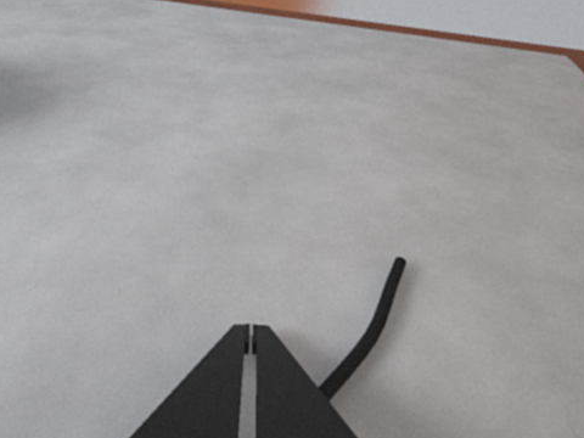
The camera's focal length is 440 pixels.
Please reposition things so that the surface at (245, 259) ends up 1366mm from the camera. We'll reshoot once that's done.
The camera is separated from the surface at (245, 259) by 195mm.
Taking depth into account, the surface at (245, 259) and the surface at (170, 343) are 52mm apart.
